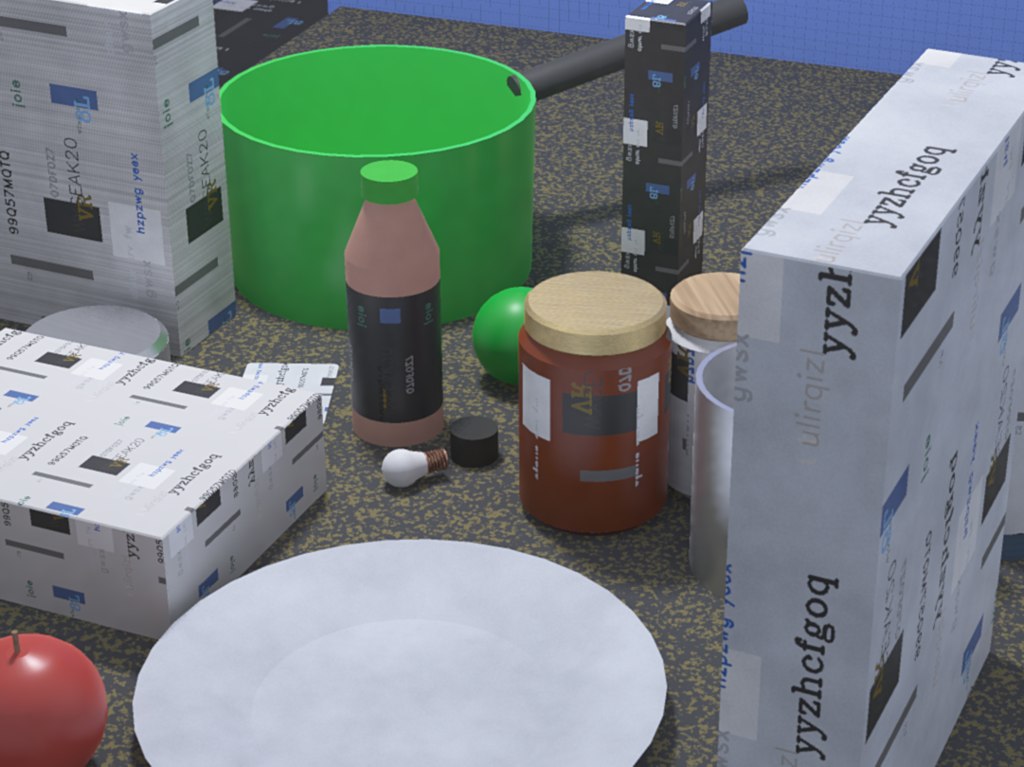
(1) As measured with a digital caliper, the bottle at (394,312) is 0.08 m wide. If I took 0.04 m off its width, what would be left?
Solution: 0.04 m
